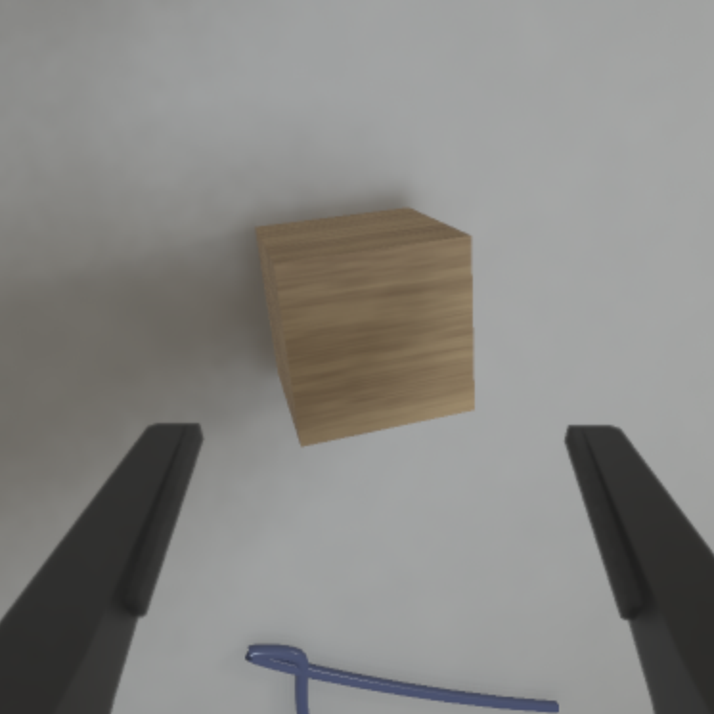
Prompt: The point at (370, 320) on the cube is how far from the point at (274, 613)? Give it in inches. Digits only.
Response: 6.8

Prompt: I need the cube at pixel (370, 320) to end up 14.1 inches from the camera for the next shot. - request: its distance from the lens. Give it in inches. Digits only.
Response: 7

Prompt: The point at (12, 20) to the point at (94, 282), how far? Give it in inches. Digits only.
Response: 3.1

